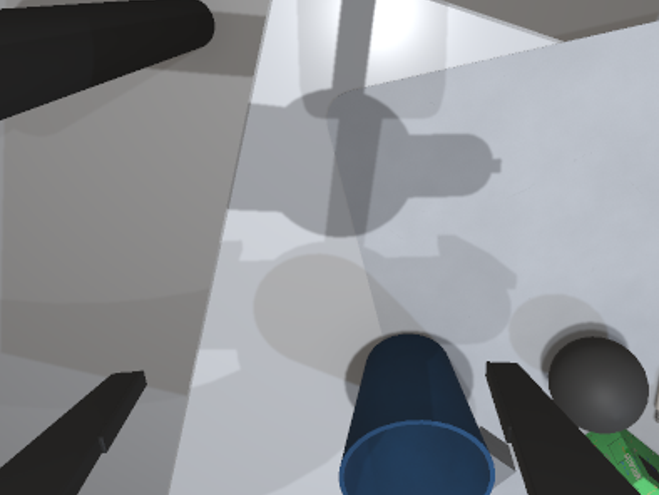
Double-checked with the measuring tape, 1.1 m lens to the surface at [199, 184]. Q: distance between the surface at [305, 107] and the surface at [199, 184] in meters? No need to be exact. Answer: 0.83 m.
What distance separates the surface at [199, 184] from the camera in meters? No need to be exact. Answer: 1.1 m.
